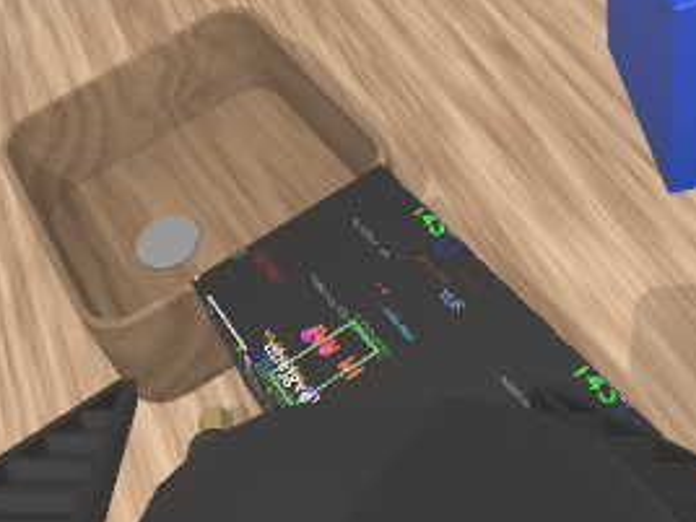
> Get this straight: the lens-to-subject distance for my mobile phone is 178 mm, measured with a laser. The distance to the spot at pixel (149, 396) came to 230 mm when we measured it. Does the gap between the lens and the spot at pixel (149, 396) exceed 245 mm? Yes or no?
no
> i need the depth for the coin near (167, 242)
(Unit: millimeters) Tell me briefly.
Depth: 257 mm.
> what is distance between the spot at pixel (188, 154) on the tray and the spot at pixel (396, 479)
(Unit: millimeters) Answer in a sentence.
I get 224 mm.
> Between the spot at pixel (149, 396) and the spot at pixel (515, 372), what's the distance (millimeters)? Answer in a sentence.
It comes to 95 mm.
